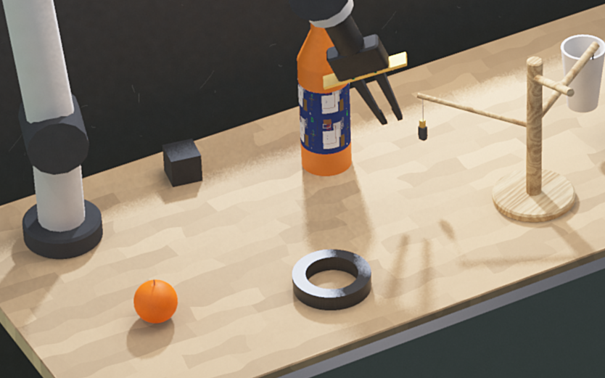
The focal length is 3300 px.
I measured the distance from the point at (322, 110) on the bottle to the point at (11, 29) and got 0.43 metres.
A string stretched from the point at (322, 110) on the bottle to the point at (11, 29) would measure 0.43 metres.
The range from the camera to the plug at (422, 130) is 3.97 metres.
